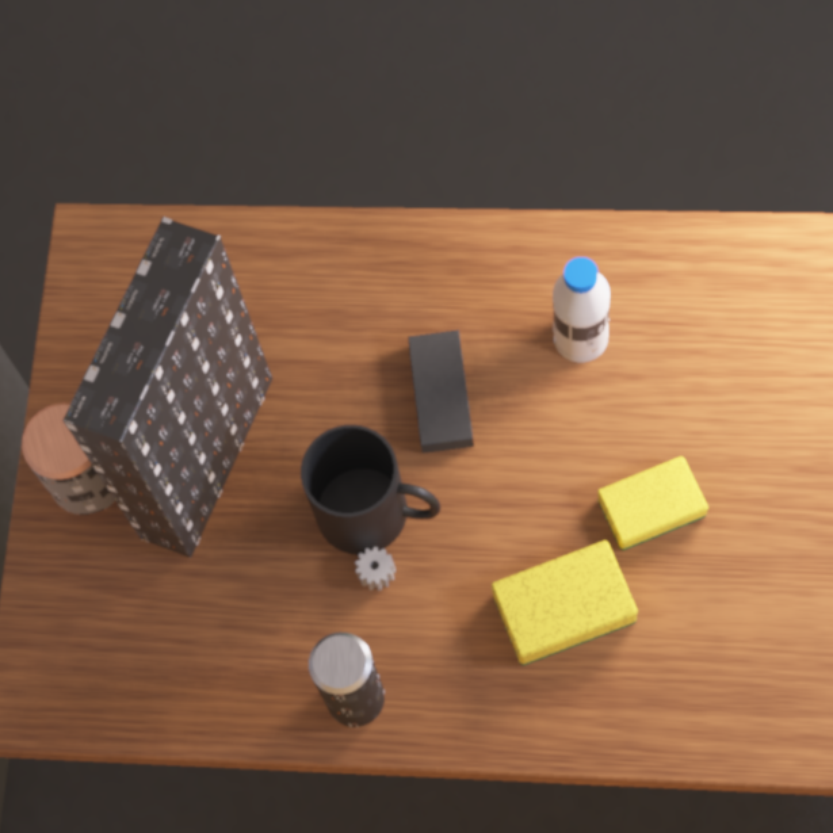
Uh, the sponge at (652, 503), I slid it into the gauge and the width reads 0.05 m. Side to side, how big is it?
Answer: 0.05 m
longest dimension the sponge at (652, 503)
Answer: 0.07 m.
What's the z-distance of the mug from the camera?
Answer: It's 1.55 m away.
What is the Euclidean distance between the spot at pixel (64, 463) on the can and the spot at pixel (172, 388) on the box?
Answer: 0.16 m
